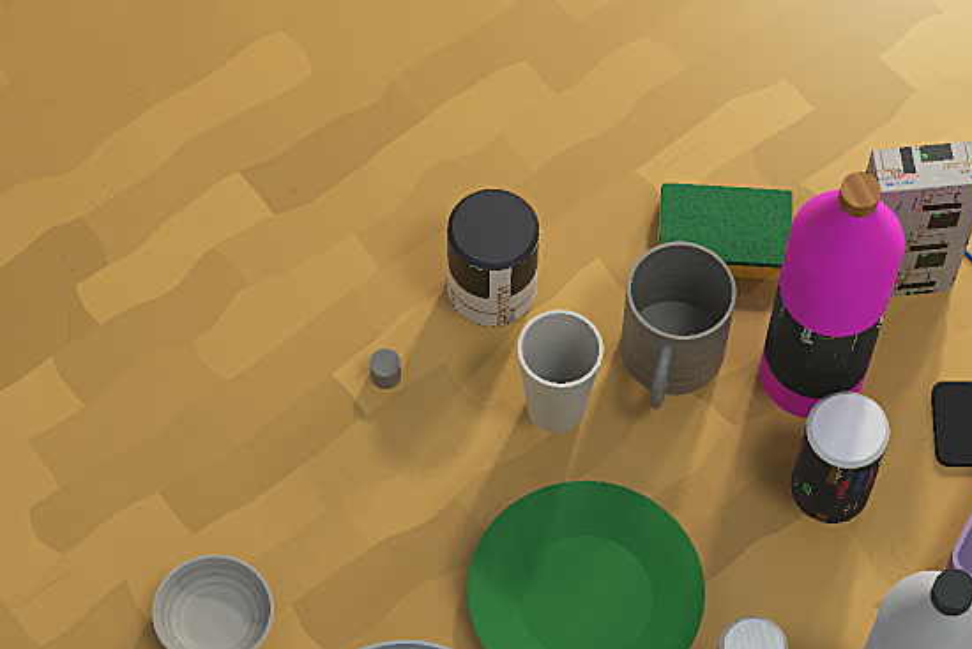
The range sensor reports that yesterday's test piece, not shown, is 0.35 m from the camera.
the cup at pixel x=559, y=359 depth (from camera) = 2.31 m
